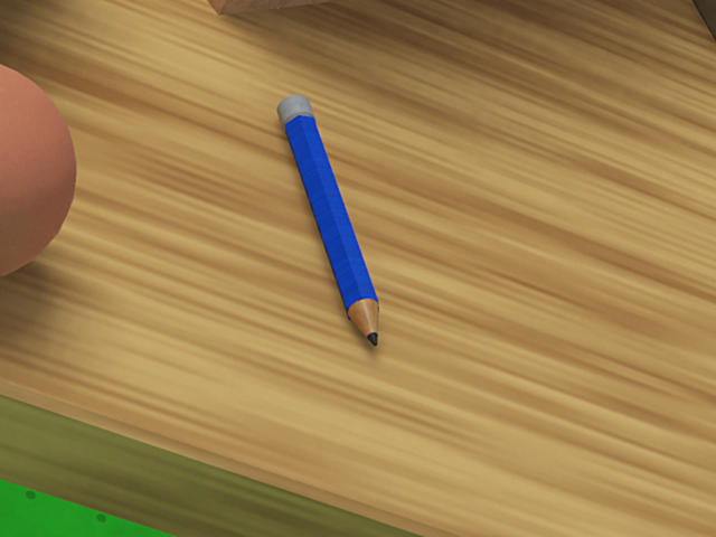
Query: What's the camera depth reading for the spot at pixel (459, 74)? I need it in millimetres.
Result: 629
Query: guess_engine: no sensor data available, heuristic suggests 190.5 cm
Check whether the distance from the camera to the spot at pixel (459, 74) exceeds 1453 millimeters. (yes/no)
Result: No.
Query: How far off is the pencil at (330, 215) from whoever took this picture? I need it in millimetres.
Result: 543
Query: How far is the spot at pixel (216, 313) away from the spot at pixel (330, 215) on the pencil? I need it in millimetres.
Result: 48
